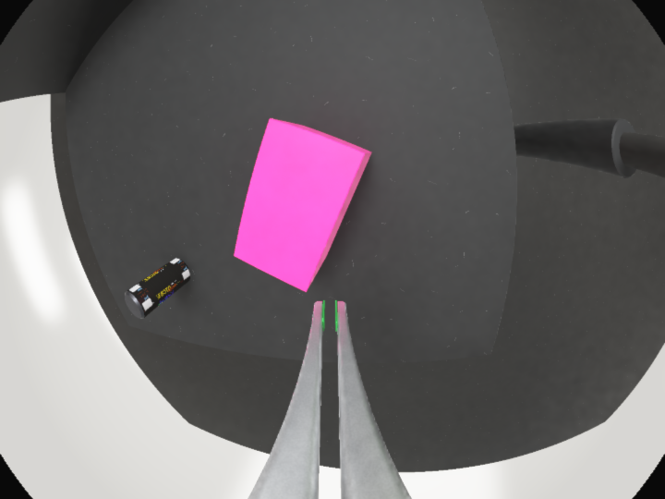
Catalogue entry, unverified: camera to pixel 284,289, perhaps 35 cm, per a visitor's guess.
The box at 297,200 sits 21 cm from the camera.
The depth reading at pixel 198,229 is 36.1 cm.
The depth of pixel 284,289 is 36.7 cm.
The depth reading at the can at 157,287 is 32.5 cm.
